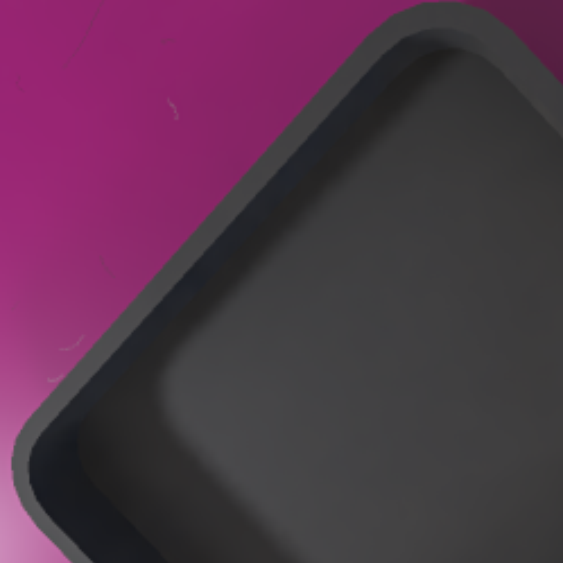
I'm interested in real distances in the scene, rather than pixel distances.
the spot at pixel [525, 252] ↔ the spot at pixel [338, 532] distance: 7.8 cm.
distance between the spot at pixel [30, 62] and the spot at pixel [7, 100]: 1.1 cm.
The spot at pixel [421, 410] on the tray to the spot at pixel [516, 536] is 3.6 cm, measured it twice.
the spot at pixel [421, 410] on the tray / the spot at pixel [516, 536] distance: 3.6 cm.
